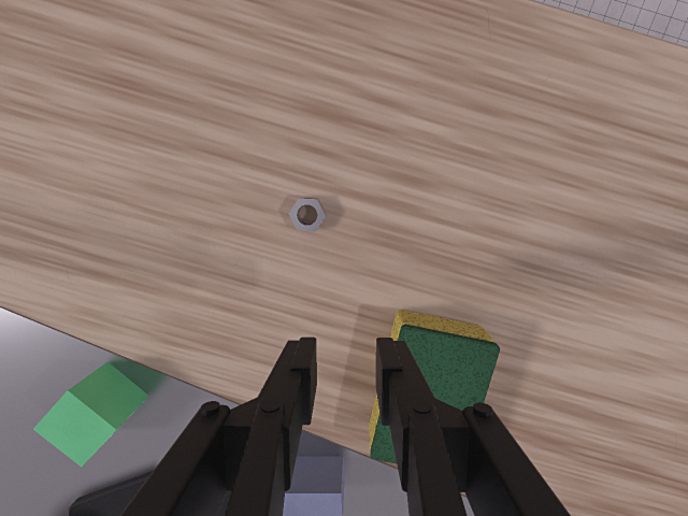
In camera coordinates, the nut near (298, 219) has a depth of 22.8 centimetres.
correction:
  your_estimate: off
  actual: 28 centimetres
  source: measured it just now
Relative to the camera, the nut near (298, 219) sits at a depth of 28 centimetres.
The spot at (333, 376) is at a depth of 31.7 centimetres.
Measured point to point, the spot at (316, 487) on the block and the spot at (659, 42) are 40.4 centimetres apart.
